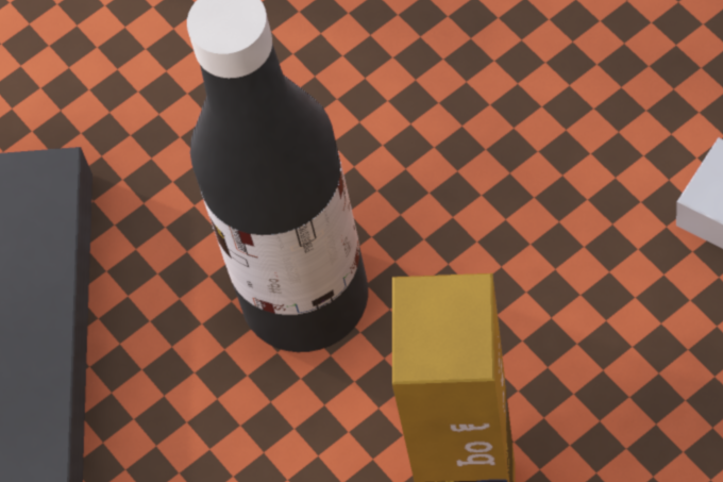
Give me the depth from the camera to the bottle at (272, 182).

0.913 m.

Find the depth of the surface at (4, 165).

Close to 1.074 m.

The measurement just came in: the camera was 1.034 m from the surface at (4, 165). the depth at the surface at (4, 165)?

That's 1.034 m.

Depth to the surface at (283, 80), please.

That's 0.858 m.

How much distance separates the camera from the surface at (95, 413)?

The camera is 1.001 m from the surface at (95, 413).

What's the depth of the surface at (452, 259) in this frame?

It's 1.018 m away.

